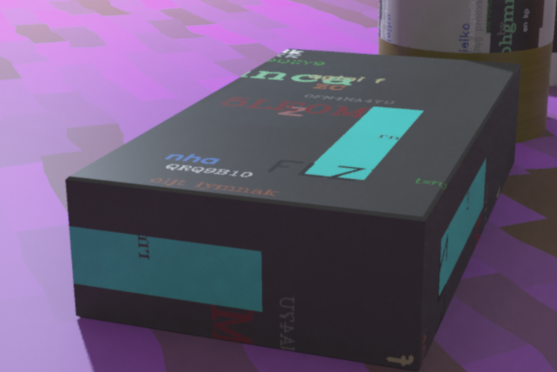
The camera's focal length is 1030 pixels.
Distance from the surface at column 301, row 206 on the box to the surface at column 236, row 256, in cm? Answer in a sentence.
Between the surface at column 301, row 206 on the box and the surface at column 236, row 256, the distance is 2.3 cm.
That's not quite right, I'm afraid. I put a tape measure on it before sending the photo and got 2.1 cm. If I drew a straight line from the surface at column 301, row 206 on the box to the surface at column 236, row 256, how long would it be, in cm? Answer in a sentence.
The segment joining the surface at column 301, row 206 on the box and the surface at column 236, row 256 has a length of 2.1 cm.
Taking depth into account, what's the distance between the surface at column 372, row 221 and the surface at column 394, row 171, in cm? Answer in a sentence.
Going straight from the surface at column 372, row 221 to the surface at column 394, row 171 covers 2.9 cm.
